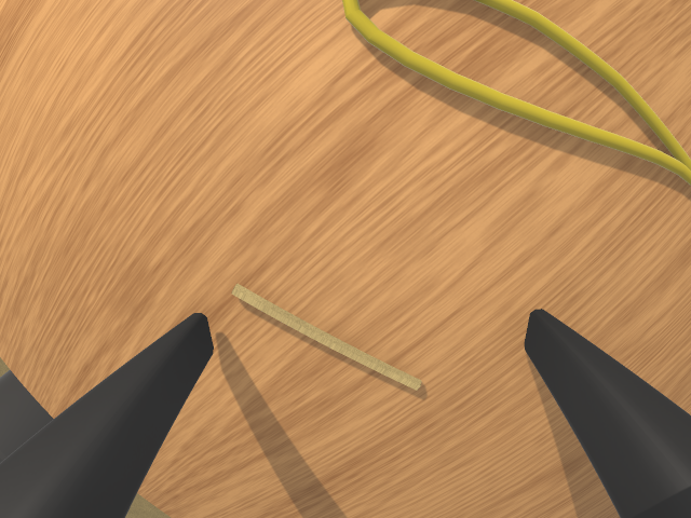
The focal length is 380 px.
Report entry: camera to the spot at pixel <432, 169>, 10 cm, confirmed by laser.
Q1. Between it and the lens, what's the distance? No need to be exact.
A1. 10 cm

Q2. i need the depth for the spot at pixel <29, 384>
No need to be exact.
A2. about 14 cm

